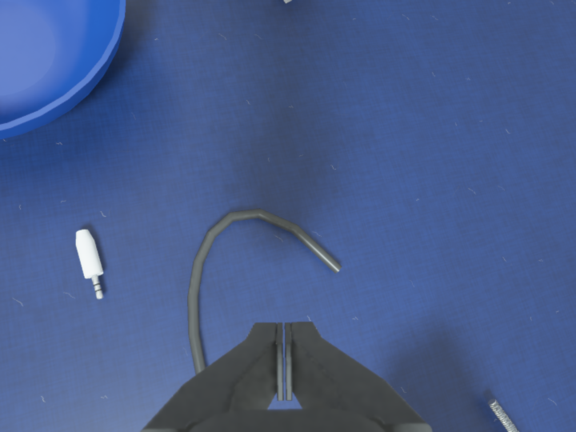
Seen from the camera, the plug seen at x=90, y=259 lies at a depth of 231 millimetres.
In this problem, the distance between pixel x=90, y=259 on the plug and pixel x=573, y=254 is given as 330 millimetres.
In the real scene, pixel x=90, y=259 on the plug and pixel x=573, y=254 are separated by 330 millimetres, point to point.
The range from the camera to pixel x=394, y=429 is 82 millimetres.
